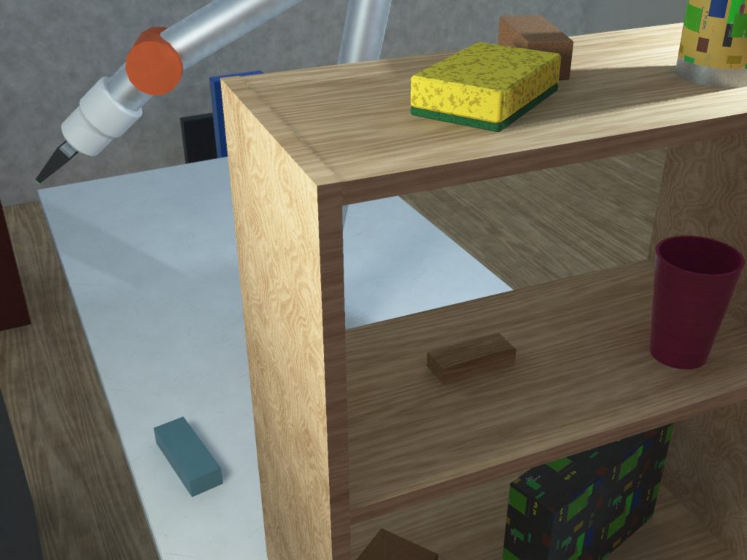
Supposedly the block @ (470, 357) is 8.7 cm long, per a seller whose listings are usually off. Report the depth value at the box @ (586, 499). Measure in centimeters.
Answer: approximately 86.7 cm
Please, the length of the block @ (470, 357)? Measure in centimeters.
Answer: approximately 8.6 cm
